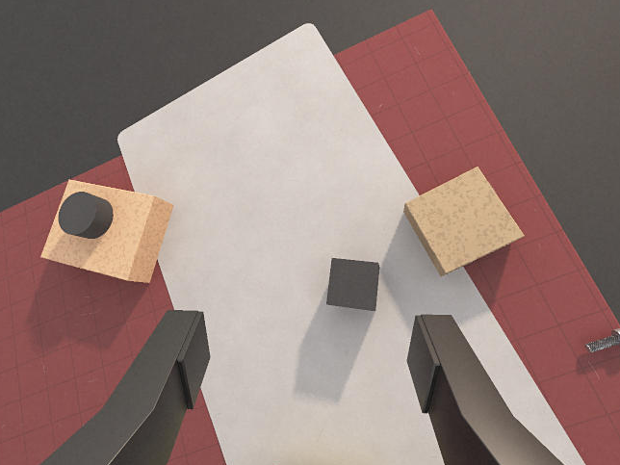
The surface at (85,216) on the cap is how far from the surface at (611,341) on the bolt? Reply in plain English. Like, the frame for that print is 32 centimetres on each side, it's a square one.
Straight line: 51.7 centimetres.
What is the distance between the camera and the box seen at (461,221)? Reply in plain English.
Maybe 32.4 centimetres.
